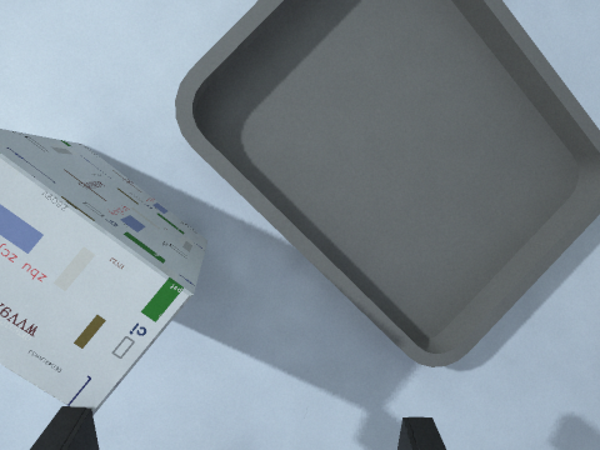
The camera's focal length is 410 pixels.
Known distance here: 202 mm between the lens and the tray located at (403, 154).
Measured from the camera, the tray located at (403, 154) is 202 mm away.
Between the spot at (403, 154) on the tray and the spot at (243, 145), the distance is 77 mm.
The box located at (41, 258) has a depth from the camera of 100 mm.
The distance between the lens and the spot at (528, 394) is 236 mm.
